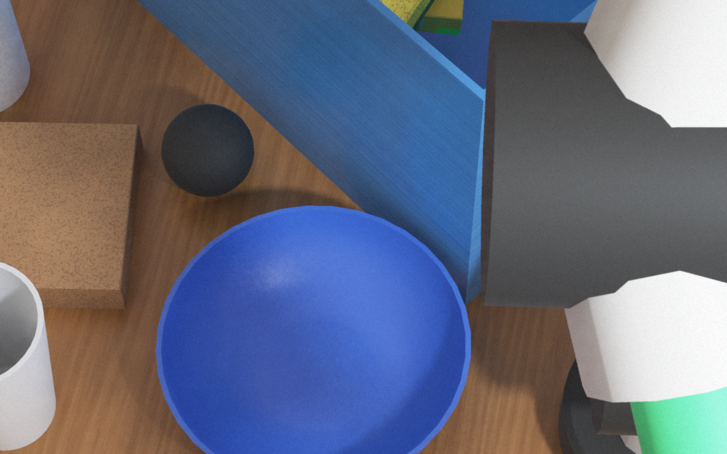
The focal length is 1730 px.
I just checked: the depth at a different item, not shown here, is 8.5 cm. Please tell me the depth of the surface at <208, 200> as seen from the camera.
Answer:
roughly 107.3 cm
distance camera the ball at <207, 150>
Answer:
roughly 102.9 cm
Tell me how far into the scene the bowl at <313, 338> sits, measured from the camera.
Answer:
roughly 102.1 cm
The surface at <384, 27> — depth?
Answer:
roughly 87.9 cm
